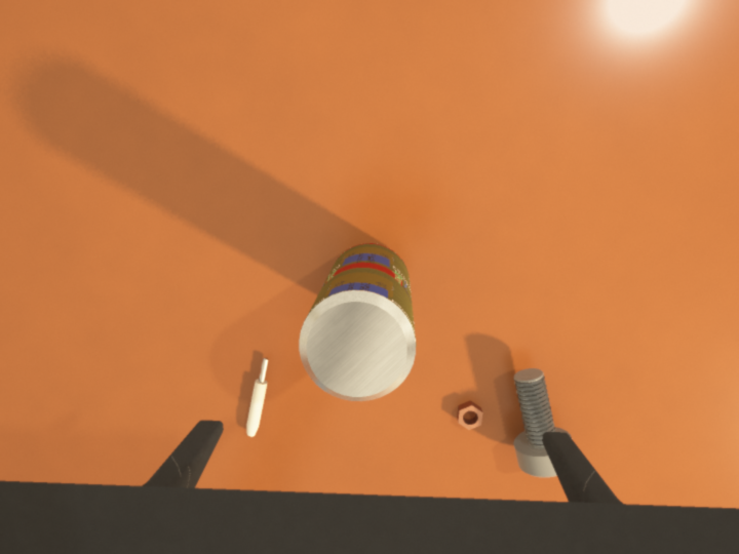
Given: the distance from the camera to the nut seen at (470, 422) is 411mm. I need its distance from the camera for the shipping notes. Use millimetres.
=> 411mm
